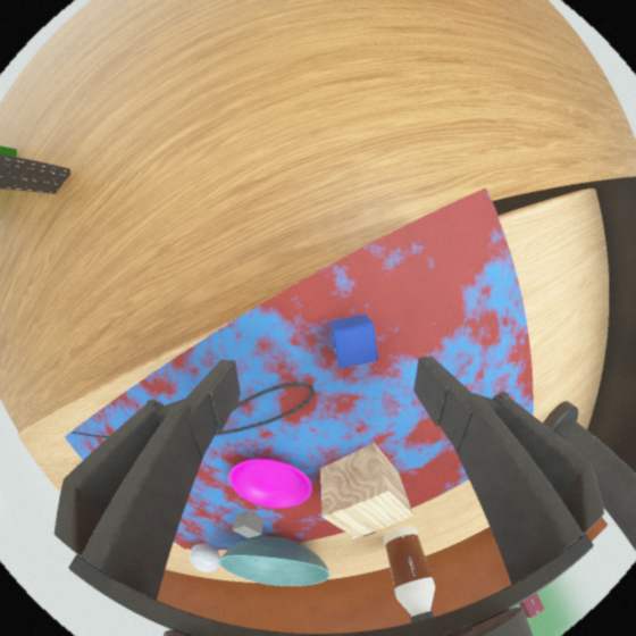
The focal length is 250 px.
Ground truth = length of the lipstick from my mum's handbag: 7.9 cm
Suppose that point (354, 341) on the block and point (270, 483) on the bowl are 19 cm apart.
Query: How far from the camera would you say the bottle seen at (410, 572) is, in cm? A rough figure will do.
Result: 19 cm
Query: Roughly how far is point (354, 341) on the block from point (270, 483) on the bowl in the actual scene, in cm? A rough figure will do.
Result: 19 cm
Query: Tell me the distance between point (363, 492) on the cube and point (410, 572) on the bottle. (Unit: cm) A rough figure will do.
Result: 22 cm
